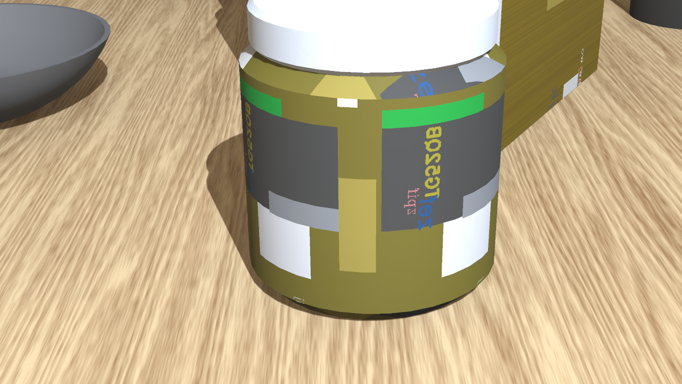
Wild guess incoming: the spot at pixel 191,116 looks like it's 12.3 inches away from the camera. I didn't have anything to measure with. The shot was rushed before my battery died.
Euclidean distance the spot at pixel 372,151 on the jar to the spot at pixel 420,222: 1.2 inches.
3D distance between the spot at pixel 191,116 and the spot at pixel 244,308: 7.6 inches.
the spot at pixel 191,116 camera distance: 19.7 inches.
